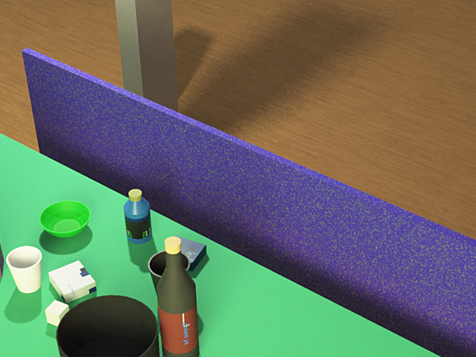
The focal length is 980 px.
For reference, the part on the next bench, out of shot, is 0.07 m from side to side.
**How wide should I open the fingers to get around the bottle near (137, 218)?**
0.06 m.

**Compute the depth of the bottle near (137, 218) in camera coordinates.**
2.23 m.

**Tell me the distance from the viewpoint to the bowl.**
2.36 m.

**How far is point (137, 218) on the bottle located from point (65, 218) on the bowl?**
0.22 m.

